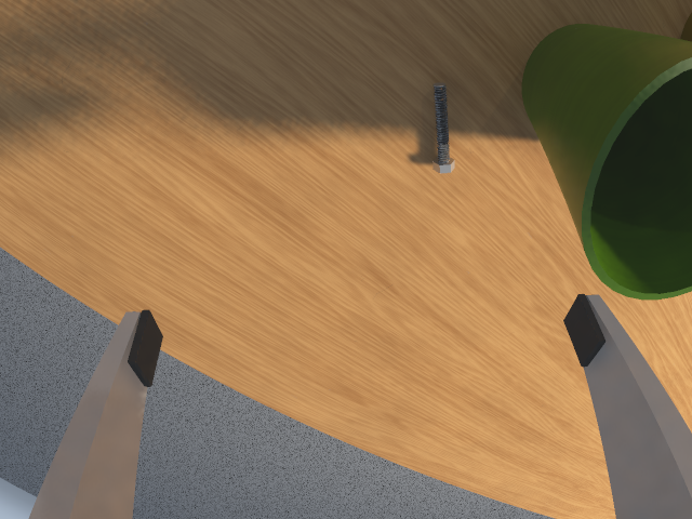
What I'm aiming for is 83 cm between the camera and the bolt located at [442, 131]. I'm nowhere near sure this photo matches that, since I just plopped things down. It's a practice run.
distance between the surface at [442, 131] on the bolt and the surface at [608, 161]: 8 cm
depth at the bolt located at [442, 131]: 20 cm
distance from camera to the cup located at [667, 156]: 16 cm
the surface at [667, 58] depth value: 9 cm
